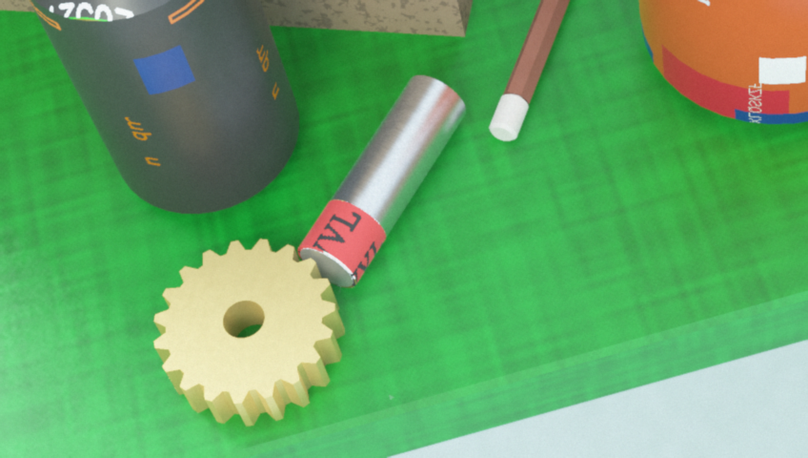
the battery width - 2 centimetres
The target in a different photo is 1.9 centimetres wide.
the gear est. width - 5.6 centimetres
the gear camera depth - 56.3 centimetres
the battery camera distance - 58.3 centimetres
